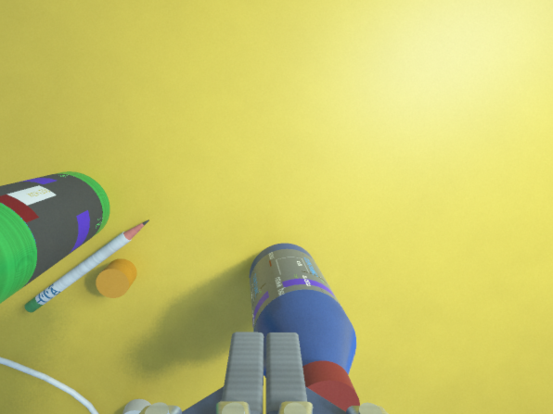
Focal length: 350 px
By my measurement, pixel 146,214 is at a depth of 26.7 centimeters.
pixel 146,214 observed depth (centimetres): 26.7
